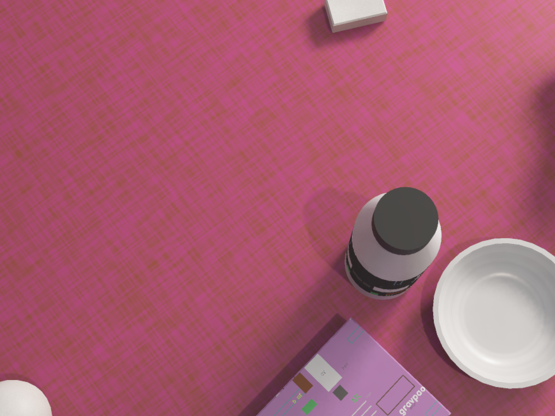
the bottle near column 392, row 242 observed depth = 0.4m
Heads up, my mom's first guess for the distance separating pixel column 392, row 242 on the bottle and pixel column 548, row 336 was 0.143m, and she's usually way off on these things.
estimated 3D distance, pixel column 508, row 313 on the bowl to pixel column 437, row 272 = 0.047m
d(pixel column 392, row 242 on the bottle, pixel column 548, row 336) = 0.151m
